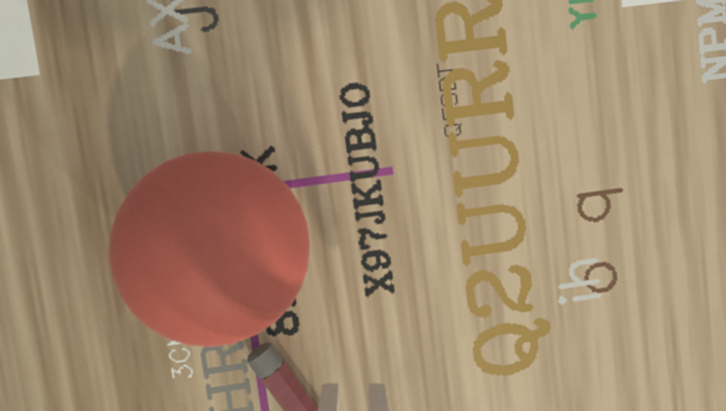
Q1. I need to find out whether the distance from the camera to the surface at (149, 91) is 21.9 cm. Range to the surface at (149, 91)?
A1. Estimated at 19.7 cm.

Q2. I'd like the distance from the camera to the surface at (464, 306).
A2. 21.1 cm.

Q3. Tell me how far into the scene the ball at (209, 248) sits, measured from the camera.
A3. Close to 14.7 cm.

